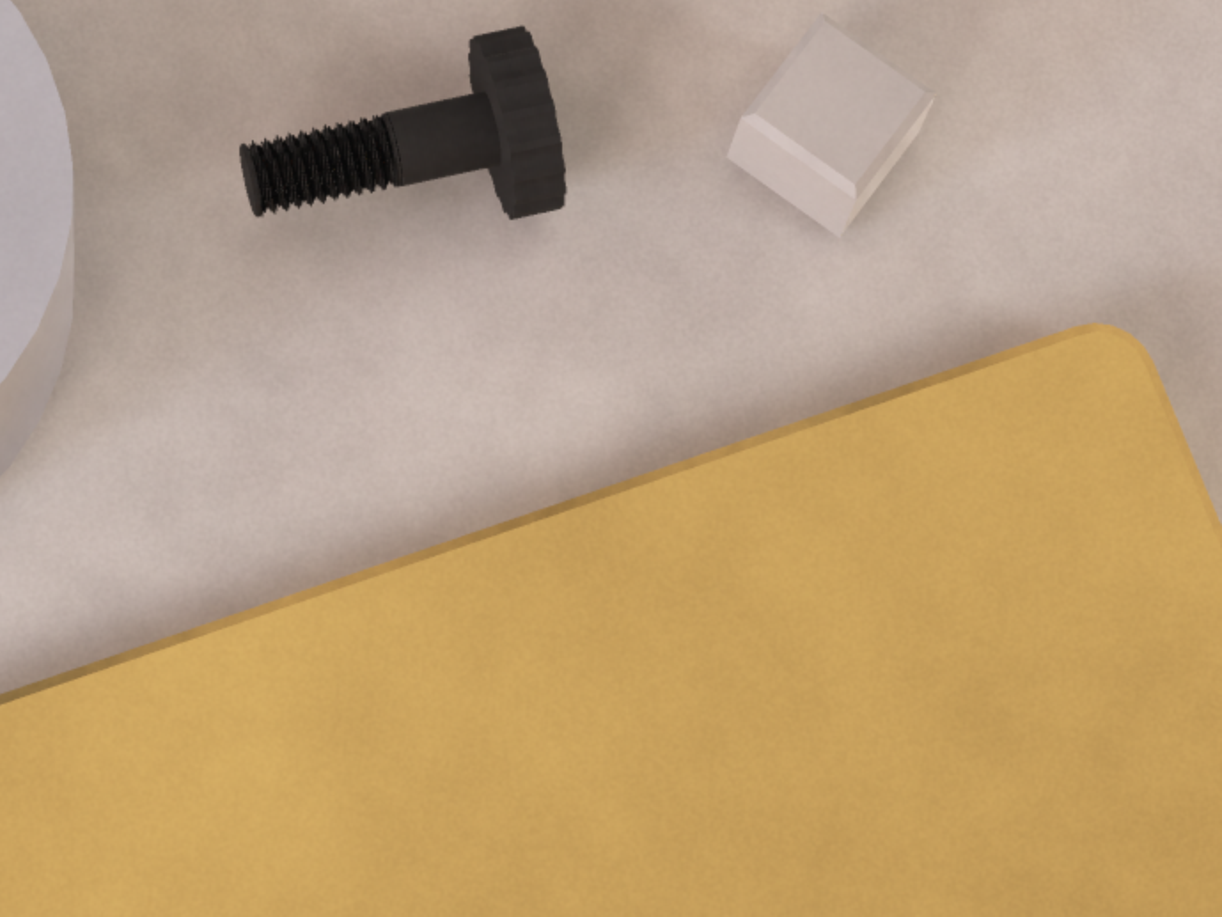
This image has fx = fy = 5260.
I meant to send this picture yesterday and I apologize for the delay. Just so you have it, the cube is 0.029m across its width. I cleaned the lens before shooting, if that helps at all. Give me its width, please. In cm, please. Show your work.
True size ≈ 2.9 cm (given)
Answer: 2.9 cm
